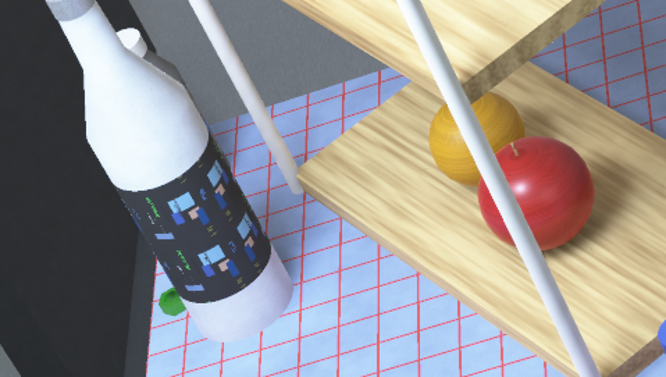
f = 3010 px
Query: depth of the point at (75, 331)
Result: Its depth is about 3.4 m.
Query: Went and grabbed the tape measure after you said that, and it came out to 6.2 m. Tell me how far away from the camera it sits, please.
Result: The depth is 6.2 m.
